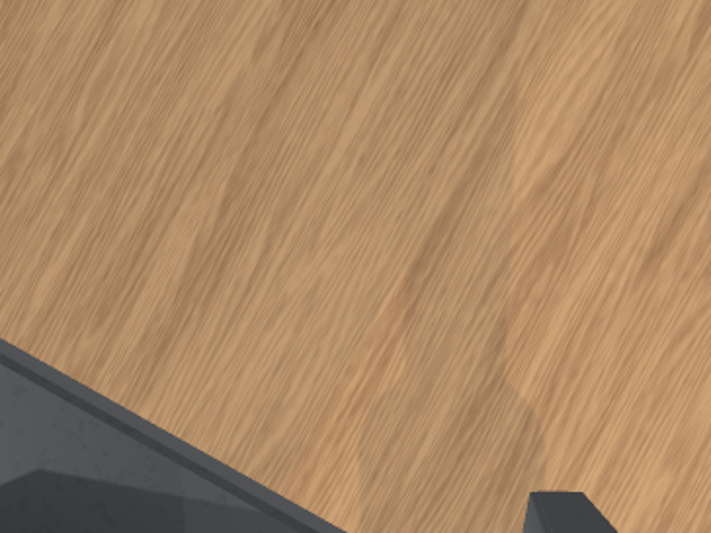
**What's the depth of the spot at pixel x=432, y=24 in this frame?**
Close to 0.917 m.

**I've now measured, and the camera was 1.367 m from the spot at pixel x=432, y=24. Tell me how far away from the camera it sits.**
1.367 m from the camera.

